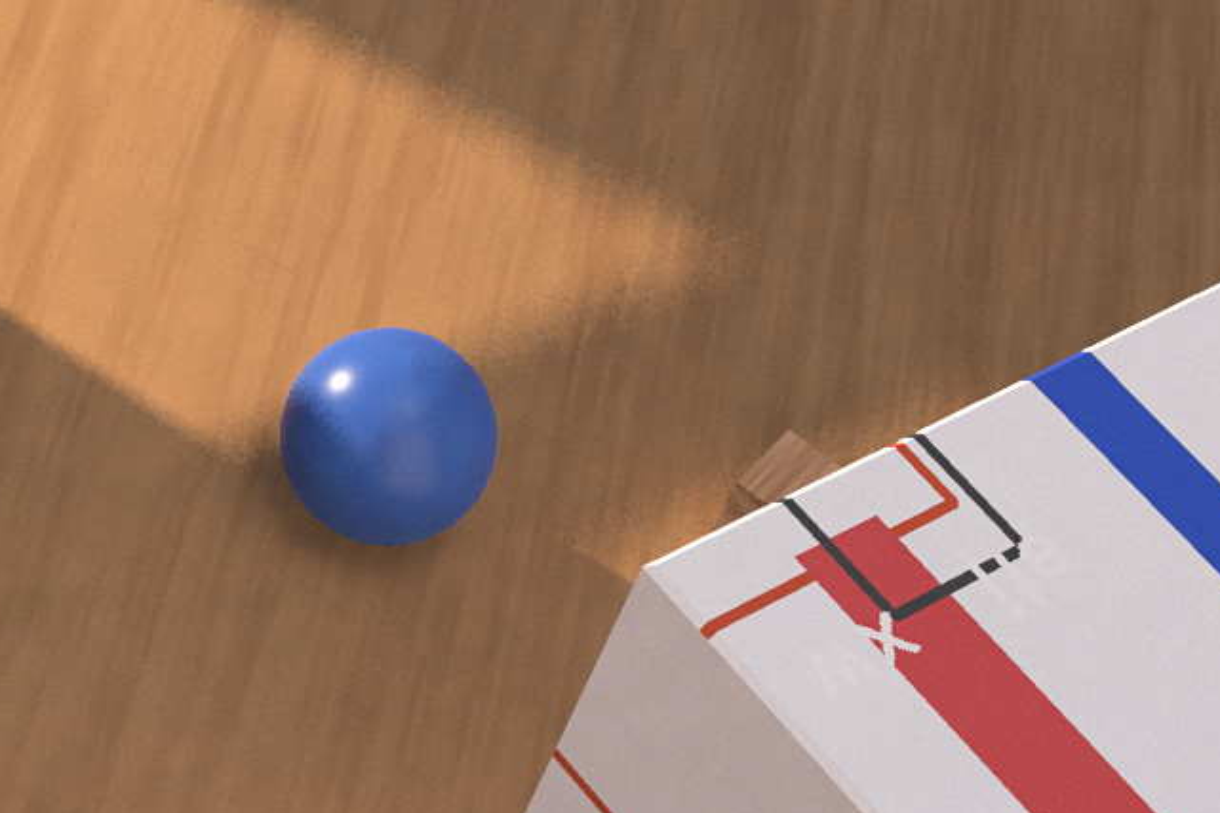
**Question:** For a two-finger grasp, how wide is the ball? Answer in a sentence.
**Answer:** The width across the ball works out to 1.6 inches.

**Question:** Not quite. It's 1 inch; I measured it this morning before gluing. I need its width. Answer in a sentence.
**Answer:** For the ball, the width is 1 inch.

